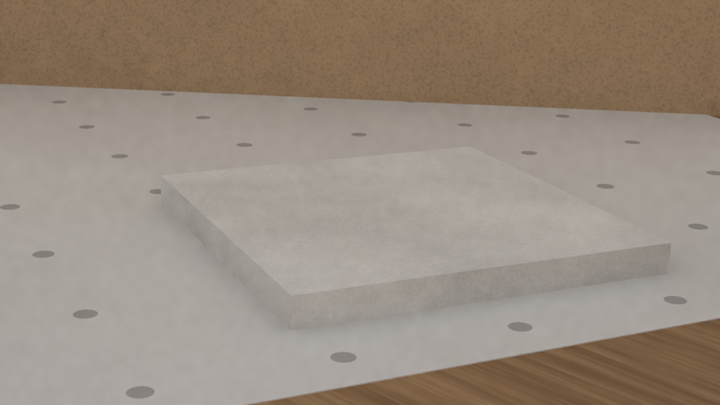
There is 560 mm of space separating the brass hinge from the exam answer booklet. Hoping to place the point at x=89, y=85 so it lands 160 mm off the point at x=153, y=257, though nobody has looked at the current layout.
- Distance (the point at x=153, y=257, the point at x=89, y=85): 200 mm
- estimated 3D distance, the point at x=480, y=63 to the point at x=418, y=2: 32 mm
